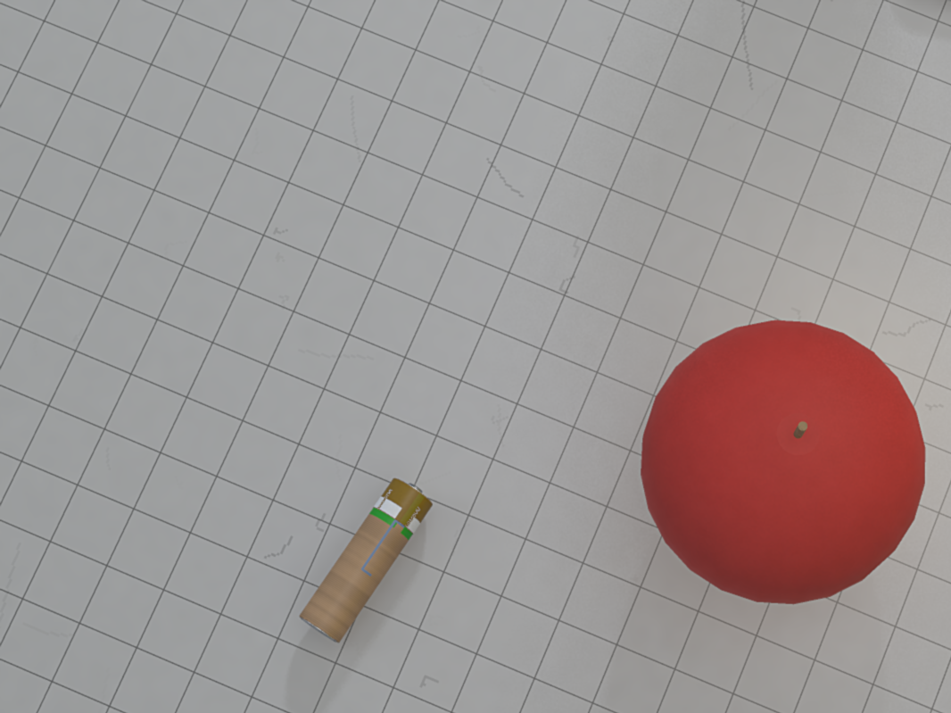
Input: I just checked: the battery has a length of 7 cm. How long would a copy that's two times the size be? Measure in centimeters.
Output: 14 cm
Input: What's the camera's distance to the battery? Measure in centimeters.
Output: 87.1 cm
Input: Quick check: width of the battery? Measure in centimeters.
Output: 1.9 cm
